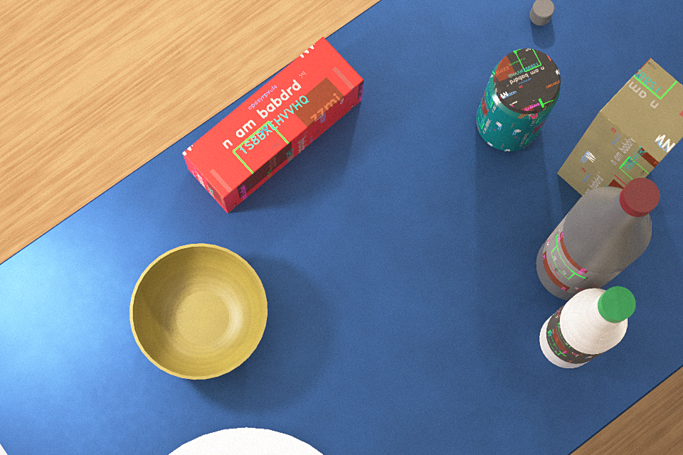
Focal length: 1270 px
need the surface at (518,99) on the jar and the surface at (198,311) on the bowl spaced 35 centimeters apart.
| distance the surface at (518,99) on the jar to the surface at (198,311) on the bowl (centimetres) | 39.6 |
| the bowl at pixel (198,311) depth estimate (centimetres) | 133.3 |
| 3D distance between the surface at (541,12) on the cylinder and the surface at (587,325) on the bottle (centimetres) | 39.6 |
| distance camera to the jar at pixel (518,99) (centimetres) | 125 |
